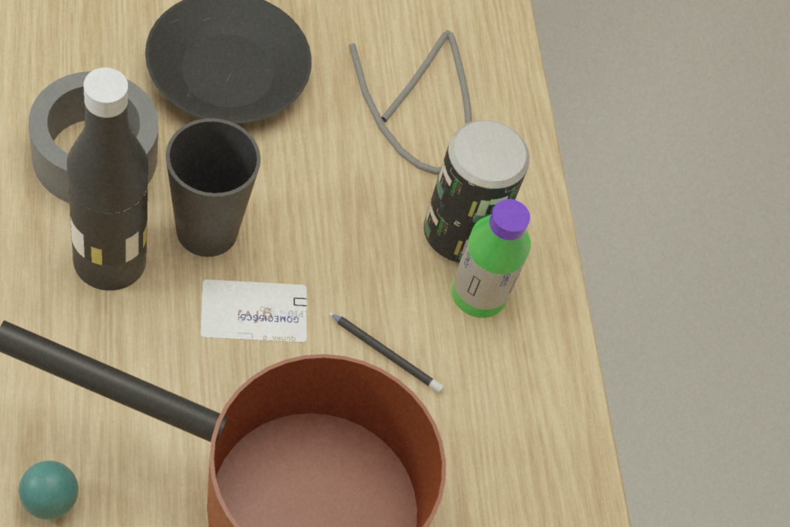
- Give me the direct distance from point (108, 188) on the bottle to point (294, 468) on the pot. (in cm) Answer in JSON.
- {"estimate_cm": 25.8}
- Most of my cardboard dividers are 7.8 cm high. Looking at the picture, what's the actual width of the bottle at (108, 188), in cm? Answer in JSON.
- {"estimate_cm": 5.8}
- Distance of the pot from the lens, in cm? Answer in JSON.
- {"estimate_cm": 113.9}
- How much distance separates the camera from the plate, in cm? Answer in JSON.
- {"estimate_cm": 132.2}
